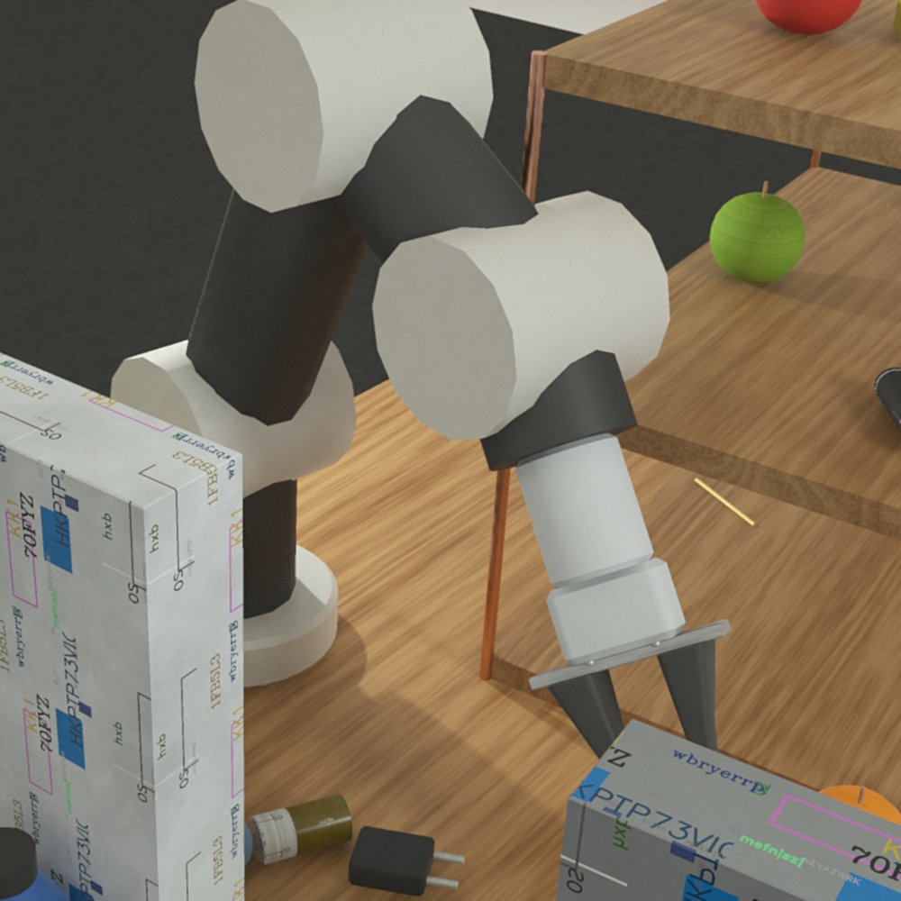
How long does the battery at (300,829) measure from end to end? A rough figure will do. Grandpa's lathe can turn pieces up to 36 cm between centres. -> around 5 cm
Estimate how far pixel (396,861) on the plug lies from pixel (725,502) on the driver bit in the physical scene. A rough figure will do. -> around 45 cm
